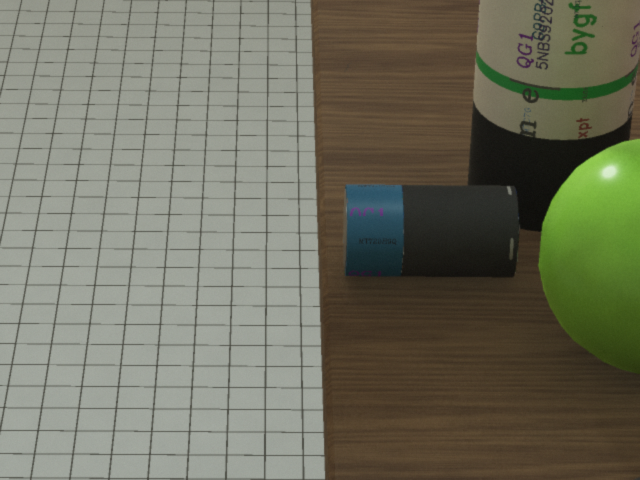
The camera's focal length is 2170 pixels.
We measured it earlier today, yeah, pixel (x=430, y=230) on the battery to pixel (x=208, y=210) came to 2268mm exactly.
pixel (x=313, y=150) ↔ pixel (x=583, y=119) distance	2391mm
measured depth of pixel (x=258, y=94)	3532mm
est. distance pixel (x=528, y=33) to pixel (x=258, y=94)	2568mm
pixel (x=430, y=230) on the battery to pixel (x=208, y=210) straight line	2268mm
